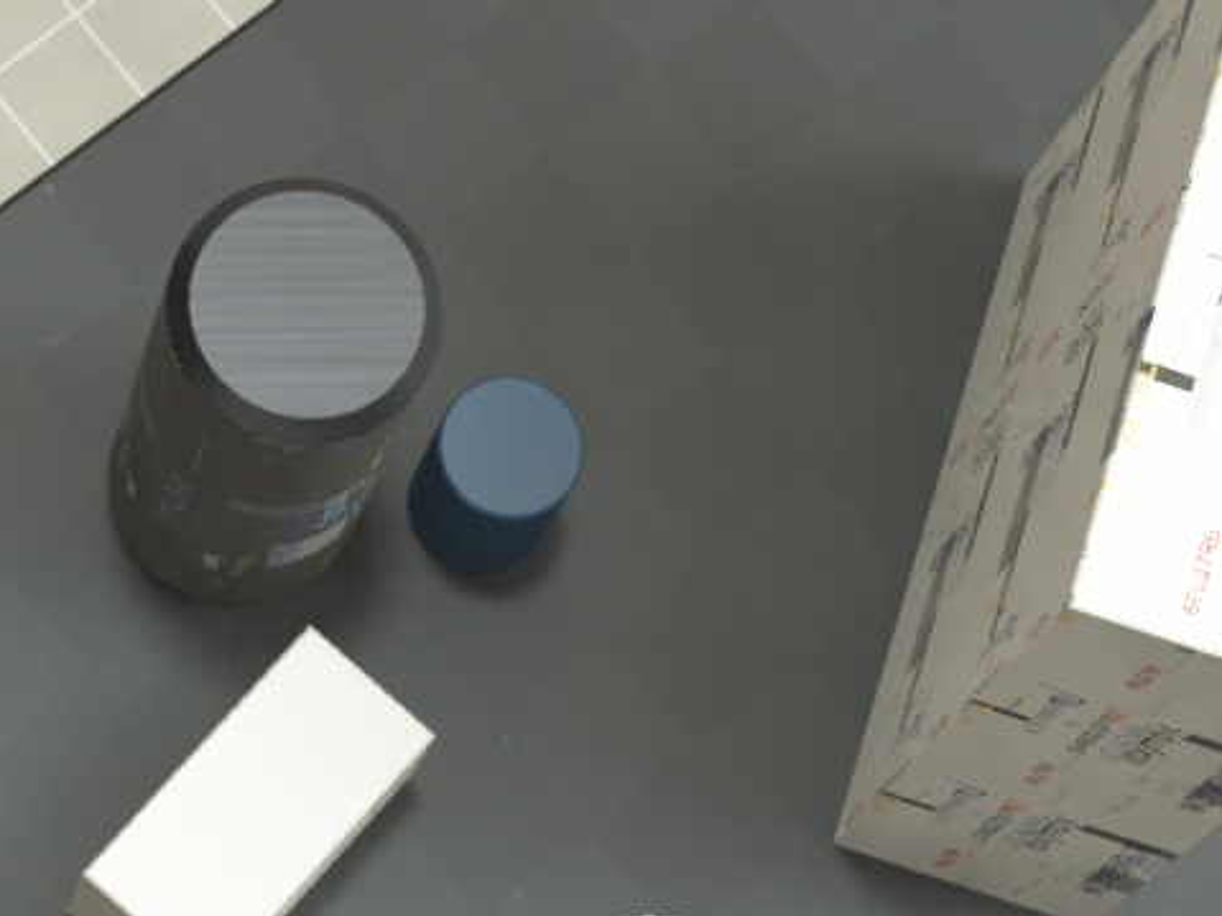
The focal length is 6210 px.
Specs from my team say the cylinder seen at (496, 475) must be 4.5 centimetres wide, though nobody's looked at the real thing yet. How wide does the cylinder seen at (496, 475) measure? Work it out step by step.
Depth ≈ 126.4 cm
Edges: (432, 442), (558, 510)
Size in the image = √((558 - 432)² + (510 - 442)²) = 143 px
Physical size = depth × size in the image / focal length = 126.4 × 143 / 6210 = 2.9 cm
